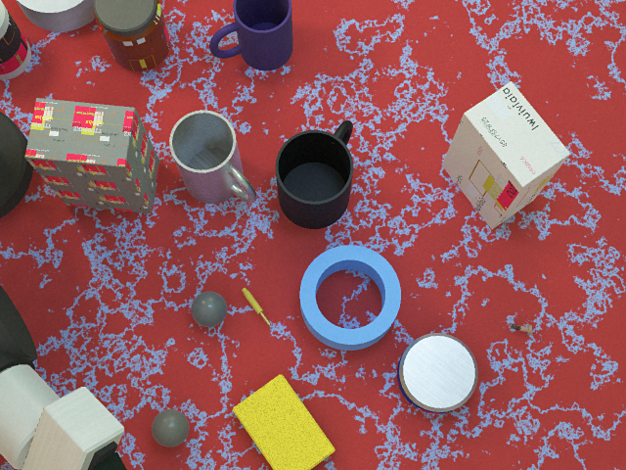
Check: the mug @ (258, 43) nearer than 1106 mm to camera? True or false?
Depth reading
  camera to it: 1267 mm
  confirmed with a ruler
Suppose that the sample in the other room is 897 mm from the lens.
false
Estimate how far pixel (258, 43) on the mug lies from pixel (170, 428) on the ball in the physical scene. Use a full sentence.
The distance from pixel (170, 428) on the ball to pixel (258, 43) on the mug is 525 mm.
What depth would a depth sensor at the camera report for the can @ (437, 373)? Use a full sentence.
Along the camera's viewing axis, the can @ (437, 373) is 1198 mm out.
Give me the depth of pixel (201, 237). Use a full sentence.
The distance from the camera to pixel (201, 237) is 1286 mm.
